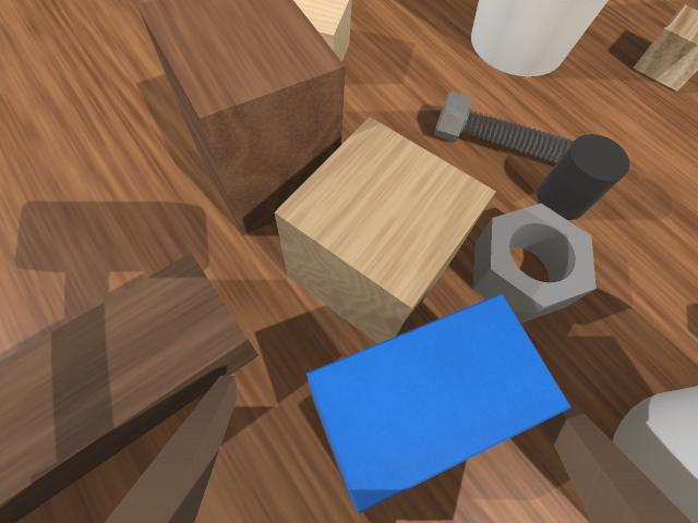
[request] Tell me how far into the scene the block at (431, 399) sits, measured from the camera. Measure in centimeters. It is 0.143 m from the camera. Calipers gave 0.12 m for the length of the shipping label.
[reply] 14.3 centimetres
